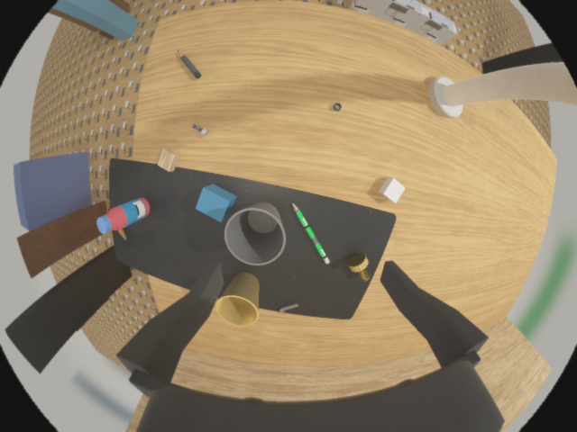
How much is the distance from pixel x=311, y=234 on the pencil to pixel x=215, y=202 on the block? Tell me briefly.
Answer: Somewhere around 6.8 inches.
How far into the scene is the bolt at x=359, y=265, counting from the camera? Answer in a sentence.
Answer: The bolt at x=359, y=265 sits about 13.1 inches away.
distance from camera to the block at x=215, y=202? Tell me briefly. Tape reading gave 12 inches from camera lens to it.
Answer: 12 inches.
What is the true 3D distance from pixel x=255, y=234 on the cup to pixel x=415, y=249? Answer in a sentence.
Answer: I get 13.9 inches.
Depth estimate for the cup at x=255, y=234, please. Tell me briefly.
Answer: 13.9 inches.
